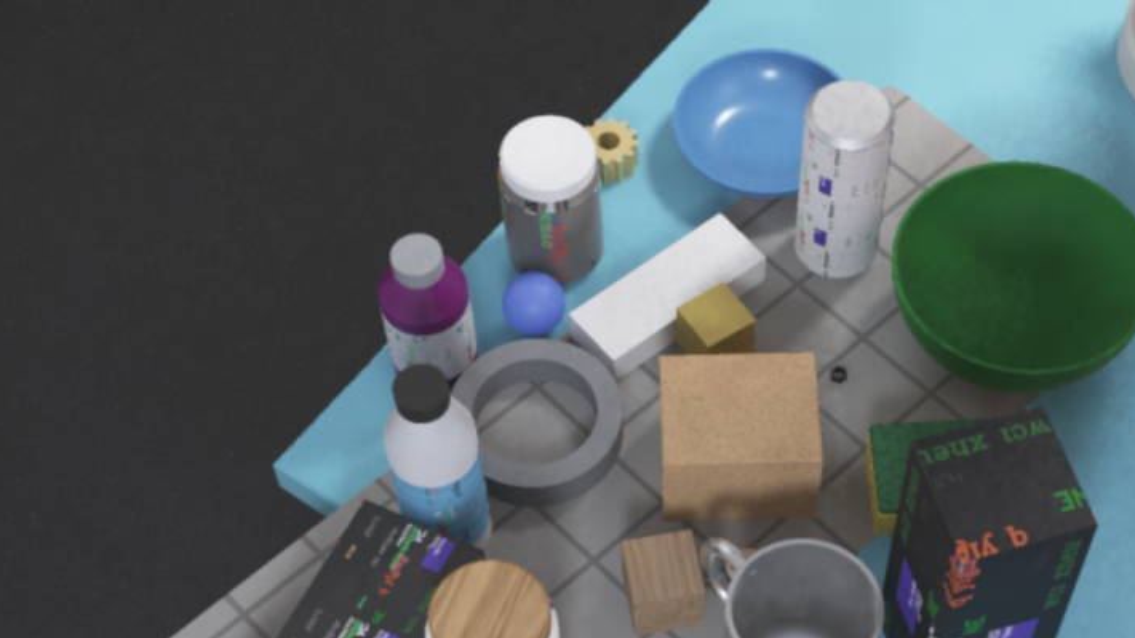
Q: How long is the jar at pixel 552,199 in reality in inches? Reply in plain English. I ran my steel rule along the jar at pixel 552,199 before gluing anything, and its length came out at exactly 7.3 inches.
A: No need to estimate: it's 7.3 inches.
